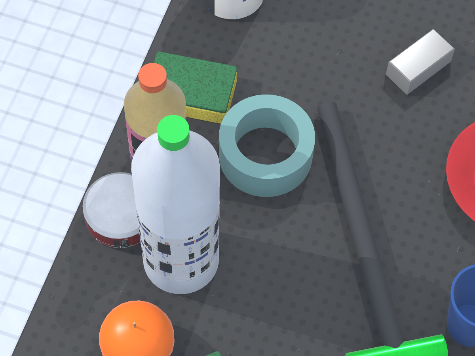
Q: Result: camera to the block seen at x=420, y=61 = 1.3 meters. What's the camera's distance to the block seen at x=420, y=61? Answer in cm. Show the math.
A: Distance from the camera ≈ 130.0 cm (your figure)
Answer: 130.0 cm
